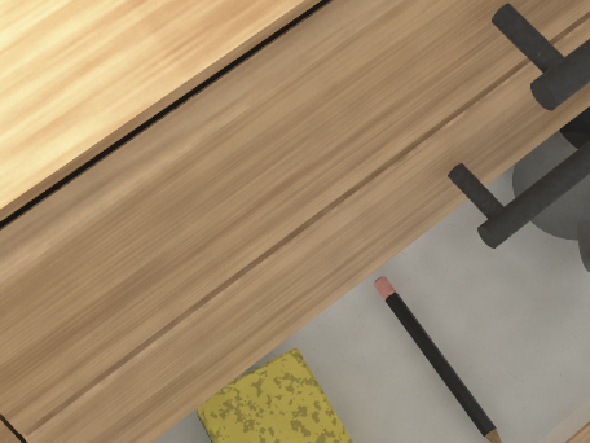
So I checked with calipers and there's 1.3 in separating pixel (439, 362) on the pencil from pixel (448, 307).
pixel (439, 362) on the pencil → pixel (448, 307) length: 1.3 in.
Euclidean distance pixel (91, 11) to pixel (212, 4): 1.2 in.
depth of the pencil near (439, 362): 22.8 in.
